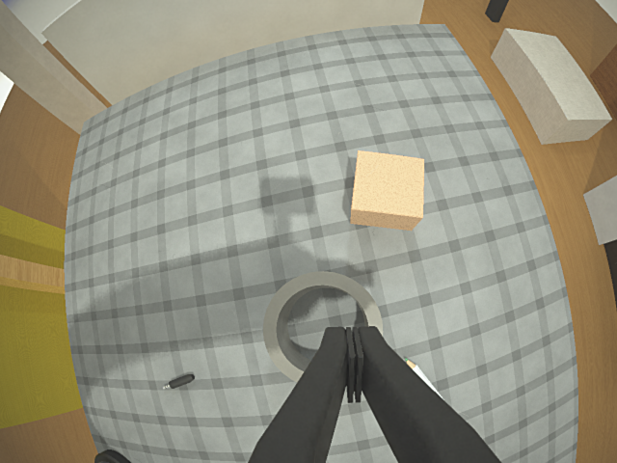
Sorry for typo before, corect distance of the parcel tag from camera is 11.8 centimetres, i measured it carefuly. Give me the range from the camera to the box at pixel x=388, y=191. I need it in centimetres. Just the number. 24.2
